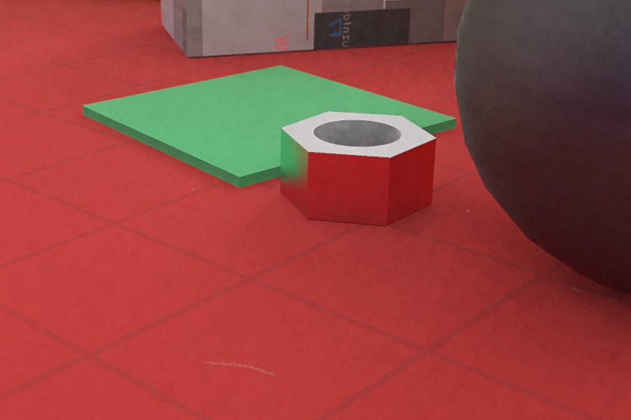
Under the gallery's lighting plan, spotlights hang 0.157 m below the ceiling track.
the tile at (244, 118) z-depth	0.246 m
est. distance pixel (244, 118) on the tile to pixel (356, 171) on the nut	0.062 m
